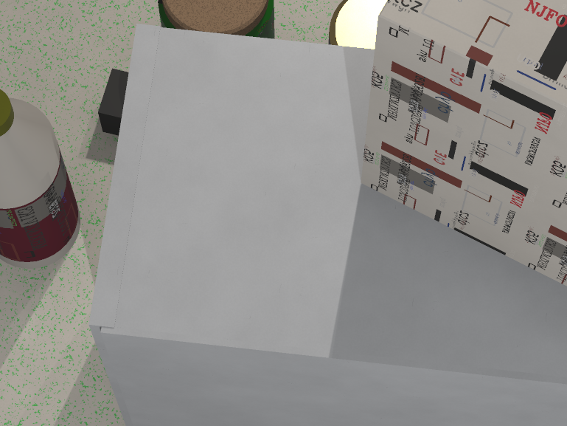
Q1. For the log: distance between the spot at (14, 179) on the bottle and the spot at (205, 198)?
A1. 7.4 inches

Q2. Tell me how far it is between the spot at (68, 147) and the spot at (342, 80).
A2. 13.6 inches

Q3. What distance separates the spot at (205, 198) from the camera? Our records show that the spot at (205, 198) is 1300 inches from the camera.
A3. That 1300 inches doesn't fit this picture. I'd estimate 39.1 inches.

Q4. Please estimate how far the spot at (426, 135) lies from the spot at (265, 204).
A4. 5.3 inches

